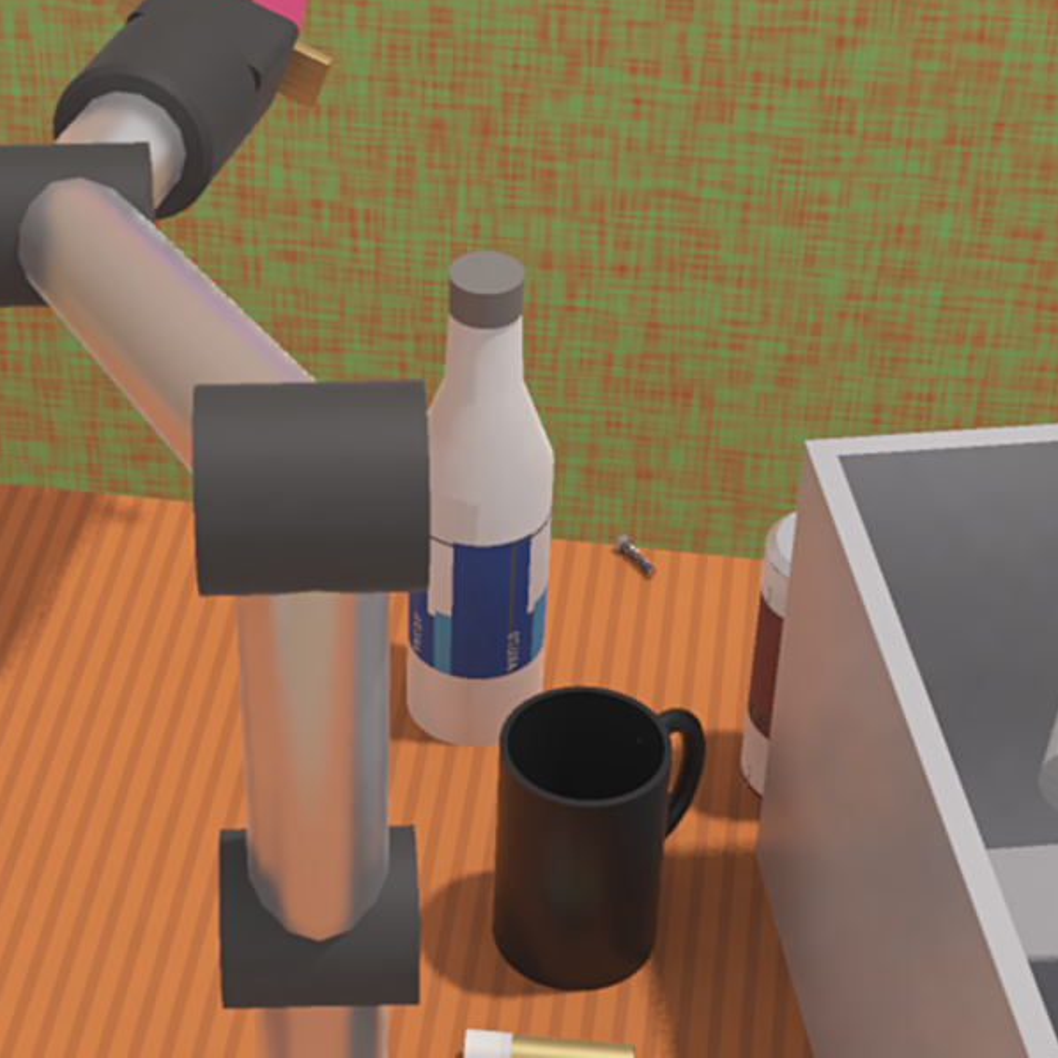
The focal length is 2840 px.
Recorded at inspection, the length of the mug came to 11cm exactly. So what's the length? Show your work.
Real size ≈ 11.0 cm (as stated)
No estimate is needed, so the answer is 11.0 cm.
